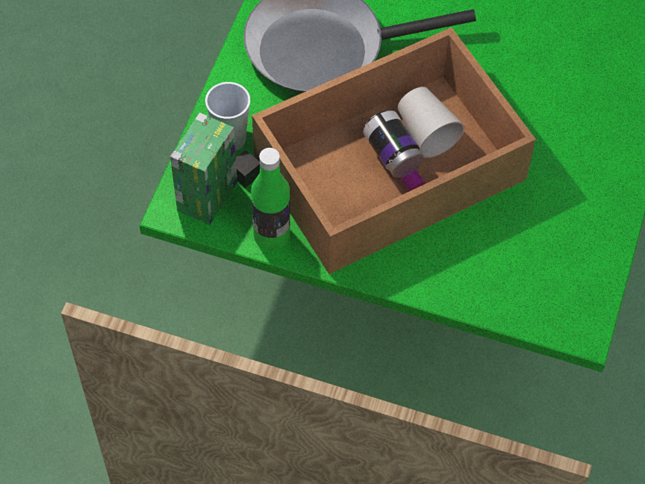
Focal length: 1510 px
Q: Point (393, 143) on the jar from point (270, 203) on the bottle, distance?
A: Around 0.25 metres
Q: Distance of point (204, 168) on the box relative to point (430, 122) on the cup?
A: Around 0.4 metres
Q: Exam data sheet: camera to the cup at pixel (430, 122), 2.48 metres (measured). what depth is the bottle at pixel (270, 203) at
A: Around 2.33 metres
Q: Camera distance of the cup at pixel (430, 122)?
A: 2.48 metres
